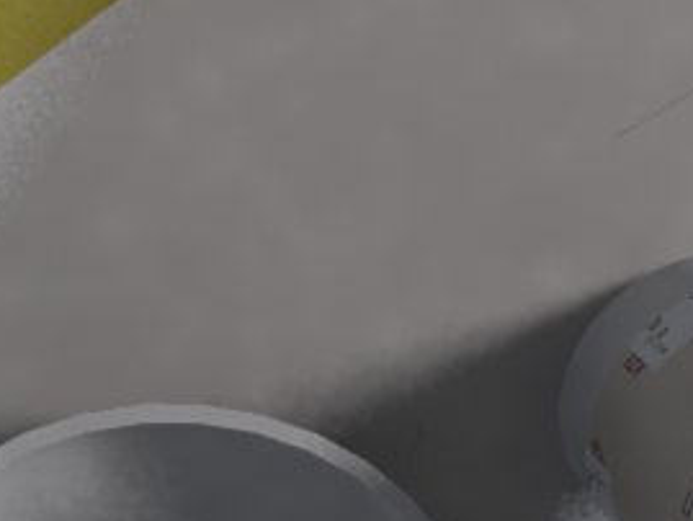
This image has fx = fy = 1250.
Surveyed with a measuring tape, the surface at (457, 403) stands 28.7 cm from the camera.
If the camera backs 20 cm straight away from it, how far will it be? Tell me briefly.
That would be 48.7 cm.
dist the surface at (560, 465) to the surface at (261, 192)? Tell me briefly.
A string stretched from the surface at (560, 465) to the surface at (261, 192) would measure 9.6 cm.
